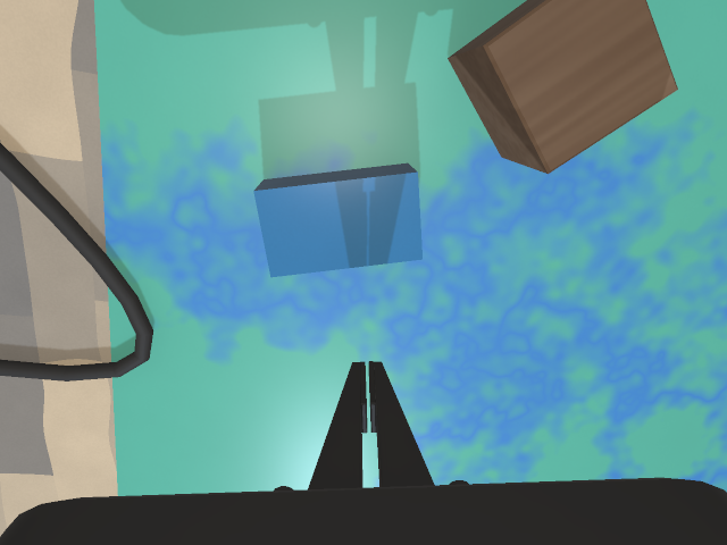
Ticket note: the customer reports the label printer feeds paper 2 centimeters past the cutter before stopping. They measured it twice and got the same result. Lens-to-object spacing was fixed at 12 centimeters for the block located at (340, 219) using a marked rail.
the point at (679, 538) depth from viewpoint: 5.8 centimeters
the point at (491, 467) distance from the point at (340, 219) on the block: 12.8 centimeters
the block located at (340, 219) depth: 12 centimeters
